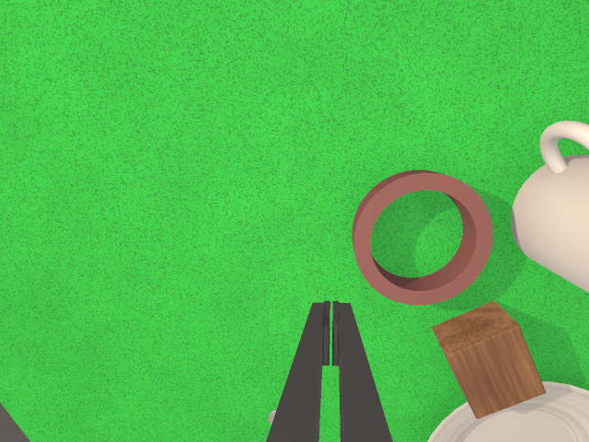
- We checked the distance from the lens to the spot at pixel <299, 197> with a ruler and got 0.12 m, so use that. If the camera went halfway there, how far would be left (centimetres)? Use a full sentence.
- Going by the figure you gave, it's 6 centimetres.
